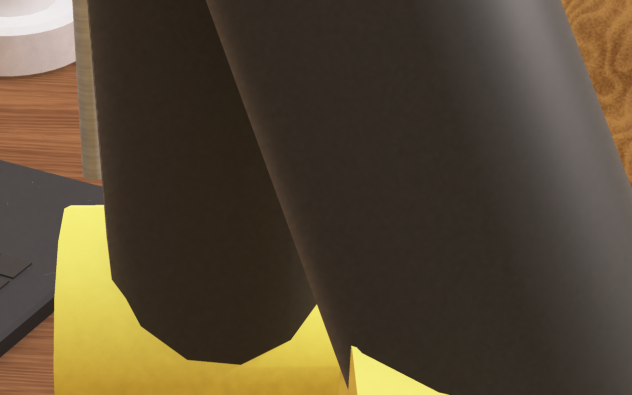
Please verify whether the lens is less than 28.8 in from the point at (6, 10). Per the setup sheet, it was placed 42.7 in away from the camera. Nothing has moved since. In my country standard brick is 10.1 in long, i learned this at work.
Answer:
No
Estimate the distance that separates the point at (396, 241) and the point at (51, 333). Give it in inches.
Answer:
19.1 in
